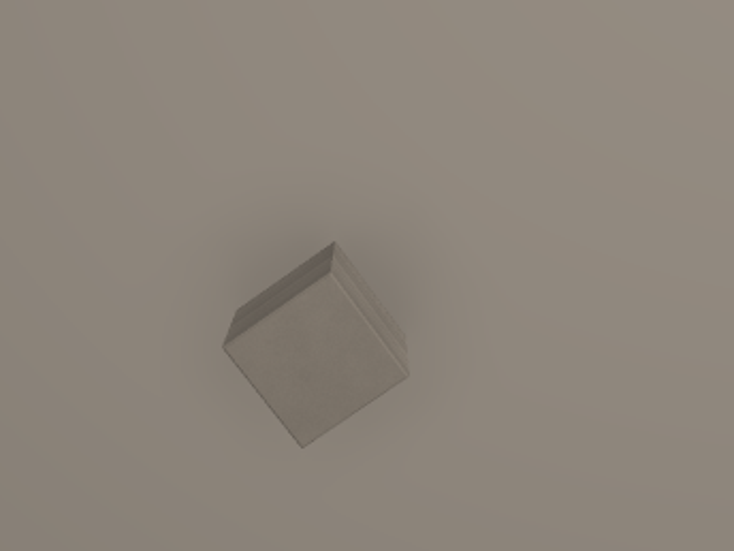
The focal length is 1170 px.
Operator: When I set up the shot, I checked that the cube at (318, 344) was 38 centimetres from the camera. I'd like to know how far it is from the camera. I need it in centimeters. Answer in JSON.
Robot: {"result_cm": 38}
